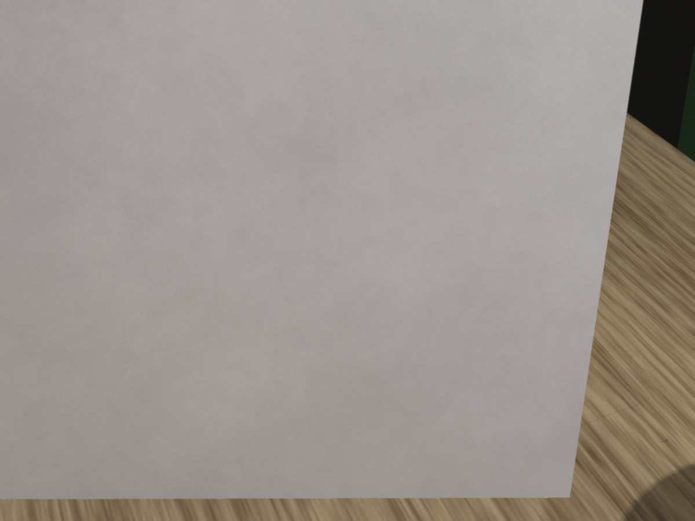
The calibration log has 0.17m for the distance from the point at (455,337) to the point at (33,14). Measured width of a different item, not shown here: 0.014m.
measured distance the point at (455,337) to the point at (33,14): 0.17m
